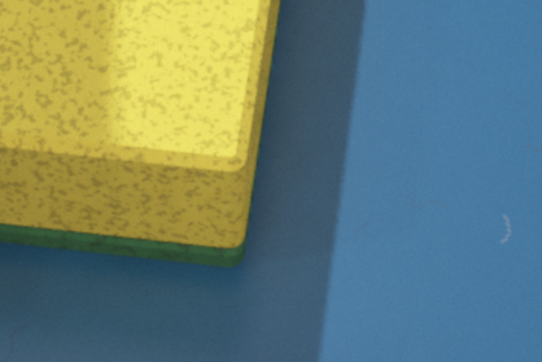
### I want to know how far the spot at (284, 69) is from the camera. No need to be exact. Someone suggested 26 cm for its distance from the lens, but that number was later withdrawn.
73 cm

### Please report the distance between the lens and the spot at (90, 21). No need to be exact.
69 cm

